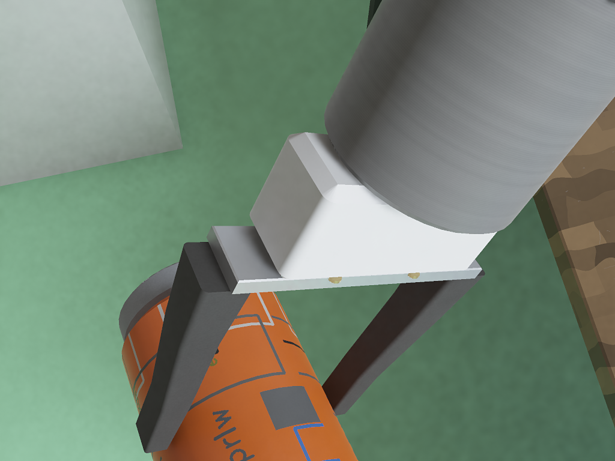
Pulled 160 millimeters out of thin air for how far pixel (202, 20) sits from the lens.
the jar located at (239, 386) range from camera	272 millimeters
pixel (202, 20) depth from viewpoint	1648 millimeters
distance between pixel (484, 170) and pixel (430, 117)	20 millimeters
